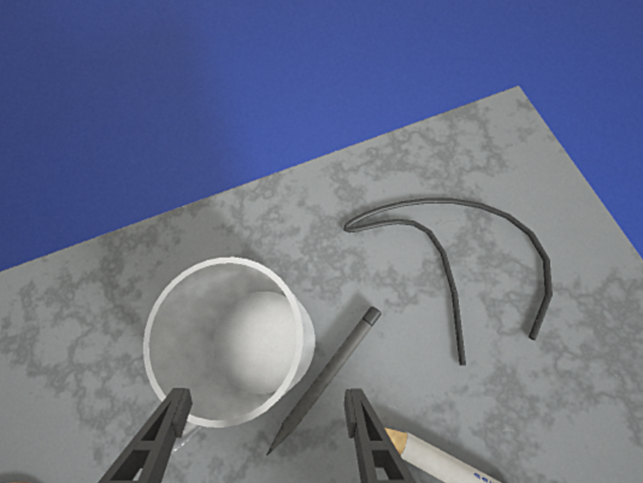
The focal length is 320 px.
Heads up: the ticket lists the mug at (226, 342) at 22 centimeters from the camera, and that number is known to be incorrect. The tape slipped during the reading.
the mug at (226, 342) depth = 24.2 centimeters.
